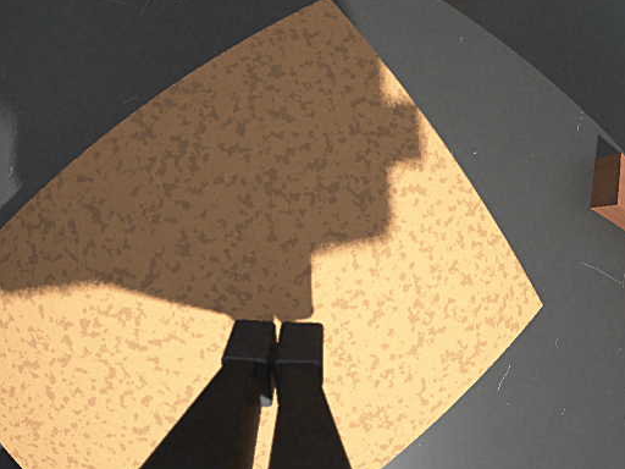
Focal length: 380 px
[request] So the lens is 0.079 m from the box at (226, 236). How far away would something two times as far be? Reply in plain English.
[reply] Going by the figure you gave, it's 0.158 m.
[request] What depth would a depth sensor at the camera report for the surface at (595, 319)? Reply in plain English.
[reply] 0.136 m.
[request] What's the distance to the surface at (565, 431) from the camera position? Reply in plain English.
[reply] Depth: 0.133 m.
